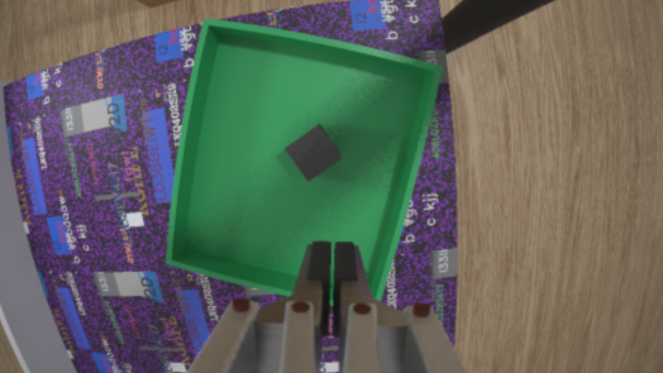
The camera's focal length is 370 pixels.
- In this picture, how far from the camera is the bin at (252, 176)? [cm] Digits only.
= 46.6
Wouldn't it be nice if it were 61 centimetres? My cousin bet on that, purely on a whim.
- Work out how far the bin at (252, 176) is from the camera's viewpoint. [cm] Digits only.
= 46.6
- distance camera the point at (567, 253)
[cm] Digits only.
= 118.6
